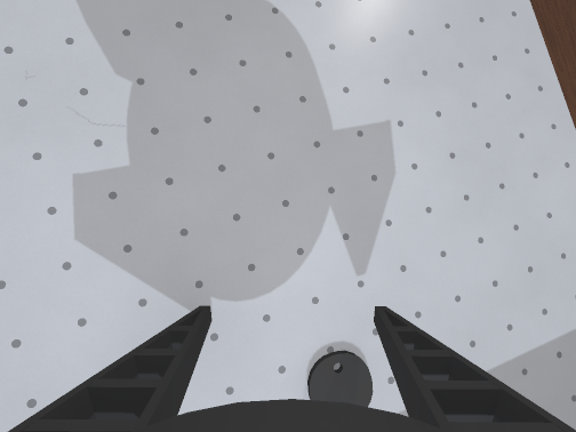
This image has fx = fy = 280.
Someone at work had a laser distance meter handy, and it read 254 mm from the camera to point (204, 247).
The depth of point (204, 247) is 254 mm.
